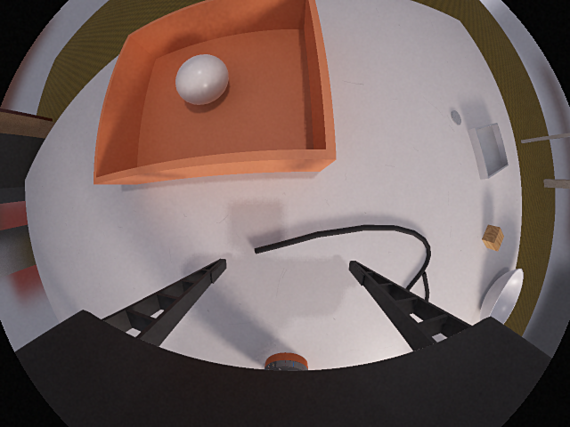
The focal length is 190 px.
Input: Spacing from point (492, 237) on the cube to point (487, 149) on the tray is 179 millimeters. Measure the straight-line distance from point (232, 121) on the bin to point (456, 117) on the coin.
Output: It comes to 387 millimeters.
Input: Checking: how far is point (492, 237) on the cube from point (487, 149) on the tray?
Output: From what you told me, 179 millimeters.
